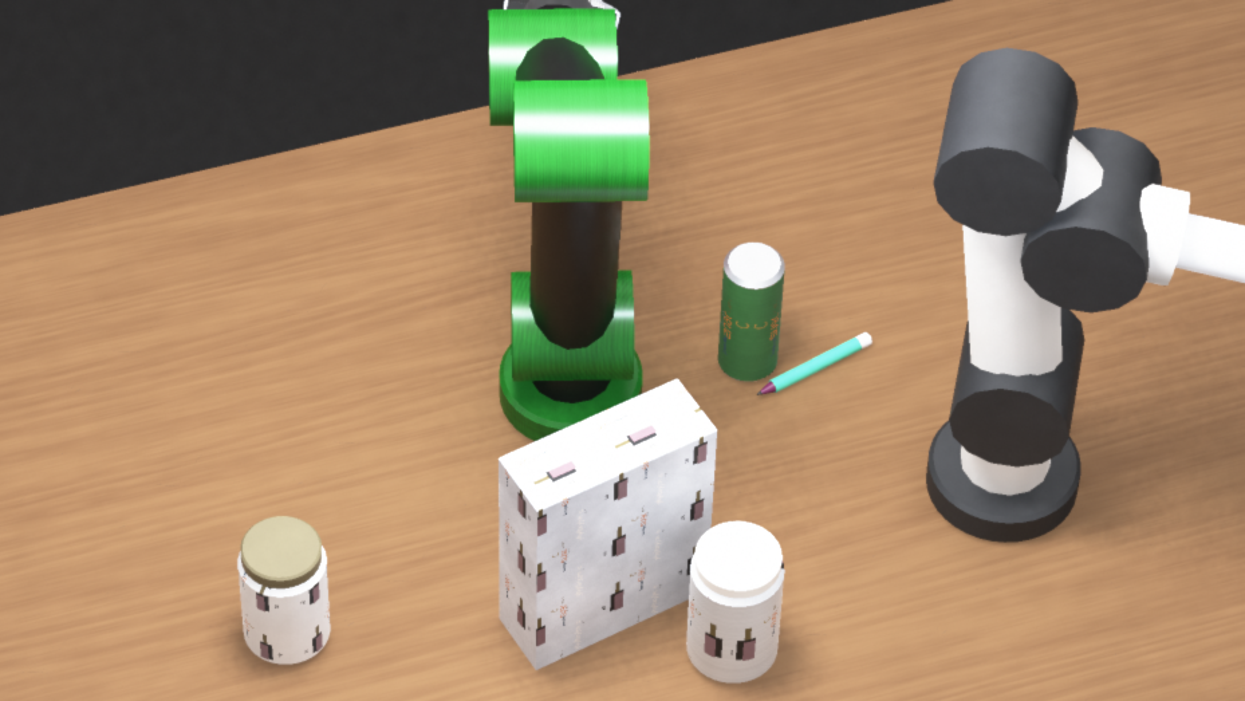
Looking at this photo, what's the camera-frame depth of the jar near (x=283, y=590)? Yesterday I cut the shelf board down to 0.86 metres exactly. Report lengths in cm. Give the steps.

Real size ≈ 7.2 cm
Edges: (240, 592), (327, 587)
Apparent size = √((327 − 240)² + (592 − 587)²) = 87 px
Focal length ≈ 4130 px
Depth = focal length × real size / apparent size = 4130 × 7.2 / 87 = 341.8 cm
